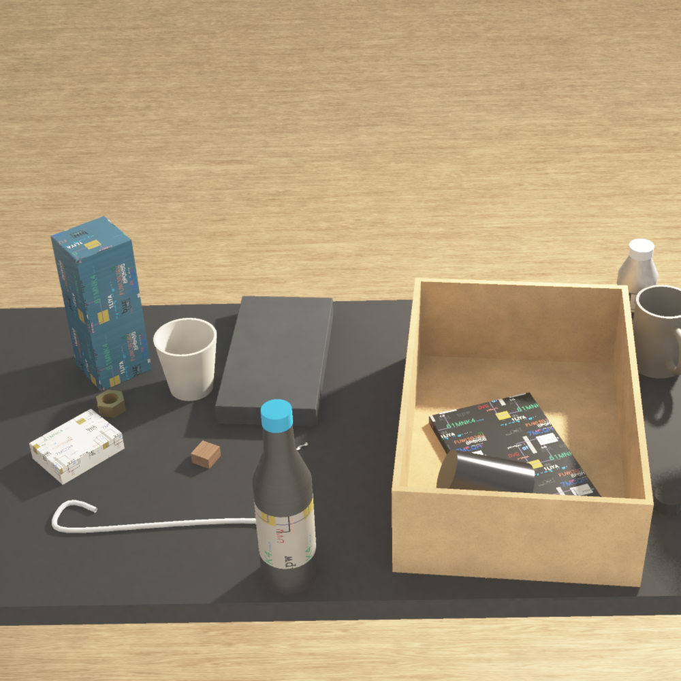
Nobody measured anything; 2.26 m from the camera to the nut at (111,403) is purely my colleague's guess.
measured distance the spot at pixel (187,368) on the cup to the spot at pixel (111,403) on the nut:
0.12 m
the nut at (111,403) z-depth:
1.6 m
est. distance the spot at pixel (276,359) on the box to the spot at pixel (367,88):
2.31 m
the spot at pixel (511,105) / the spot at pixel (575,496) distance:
2.55 m
